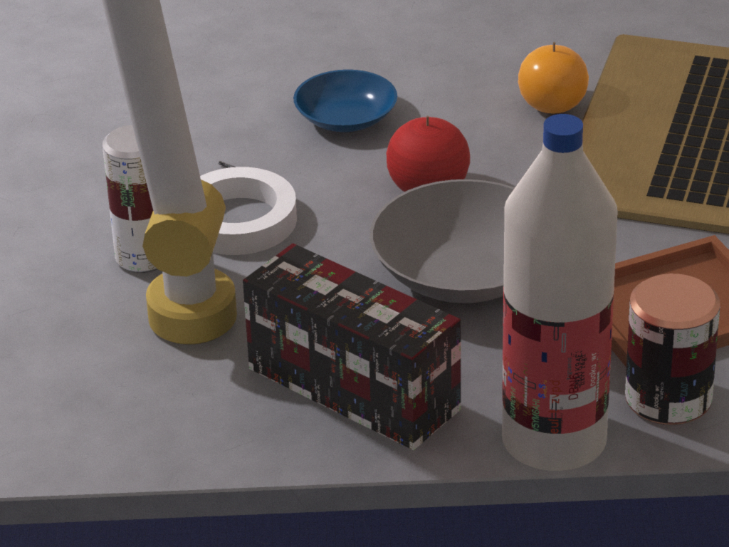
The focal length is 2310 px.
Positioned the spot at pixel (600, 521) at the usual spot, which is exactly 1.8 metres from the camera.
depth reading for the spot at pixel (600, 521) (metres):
1.8
